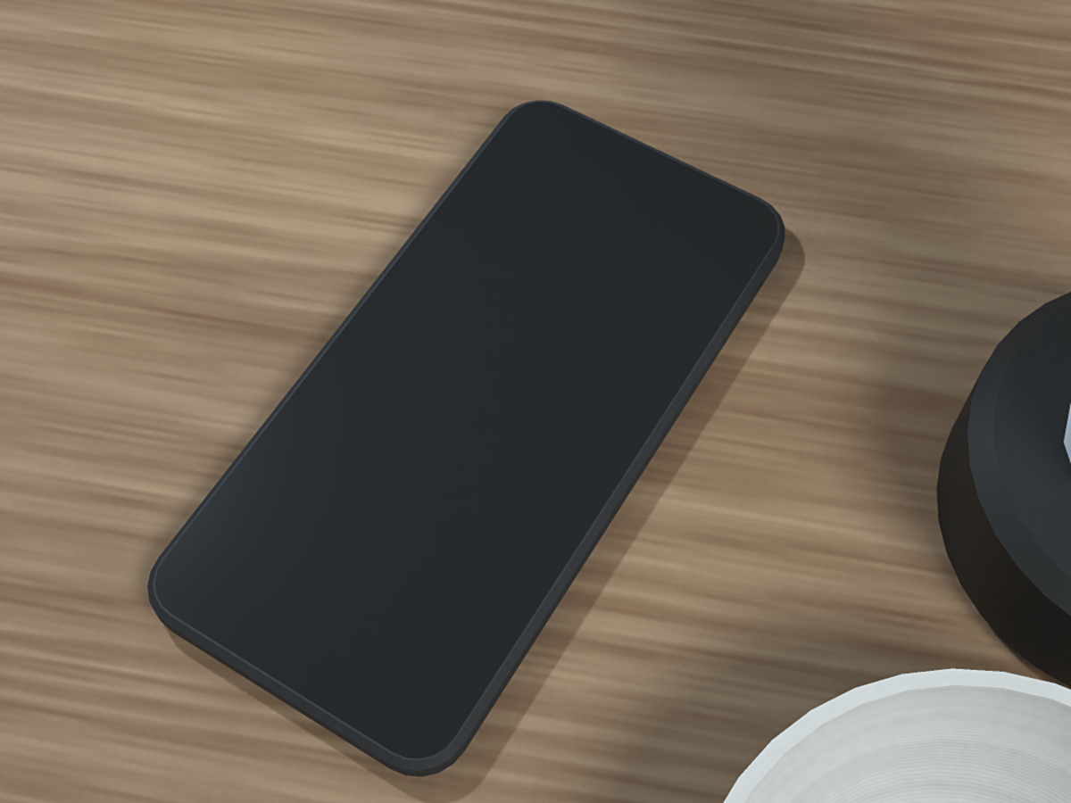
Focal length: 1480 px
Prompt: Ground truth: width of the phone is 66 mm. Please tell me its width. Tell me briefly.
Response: 66 mm

